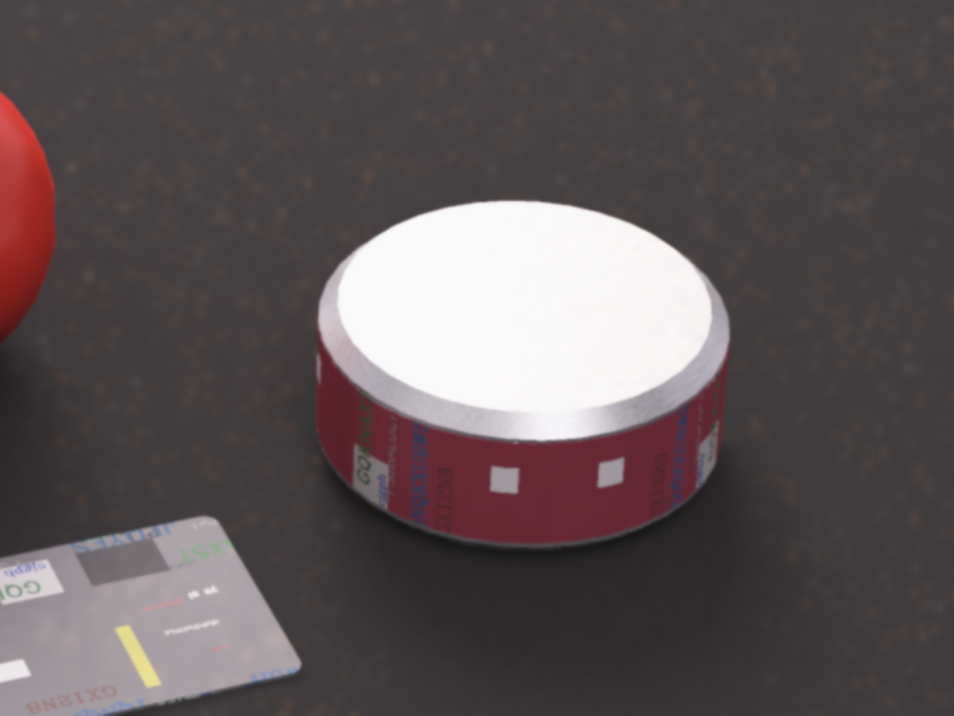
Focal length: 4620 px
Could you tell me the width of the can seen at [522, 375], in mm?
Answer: 84
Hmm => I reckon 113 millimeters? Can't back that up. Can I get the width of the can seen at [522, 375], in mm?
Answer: 84
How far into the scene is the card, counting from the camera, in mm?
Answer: 921
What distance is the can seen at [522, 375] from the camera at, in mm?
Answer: 935
